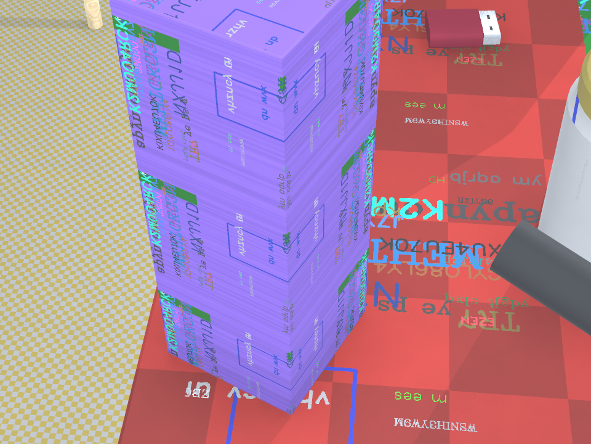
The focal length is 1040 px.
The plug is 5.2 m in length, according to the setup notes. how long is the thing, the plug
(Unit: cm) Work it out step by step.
5.2 m can't be right, so I'll go by the picture.
Distance ~ 67.7 cm
Edges: (425, 28), (499, 27)
Span in pixels = sqrt((499 - 425)**2 + (28 - 27)**2) = 74 px
Real span = distance * span in pixels / focal length = 67.7 * 74 / 1040 = 4.8 cm
